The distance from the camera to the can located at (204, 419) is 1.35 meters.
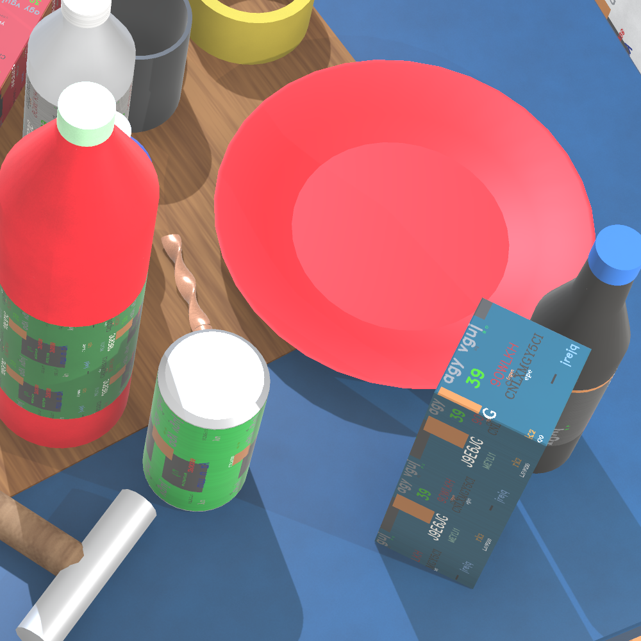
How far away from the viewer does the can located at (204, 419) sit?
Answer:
Measured from the camera, the can located at (204, 419) is 1.35 meters away.
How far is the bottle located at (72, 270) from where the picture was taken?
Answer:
The z-distance from the camera to the bottle located at (72, 270) is 1.27 meters.
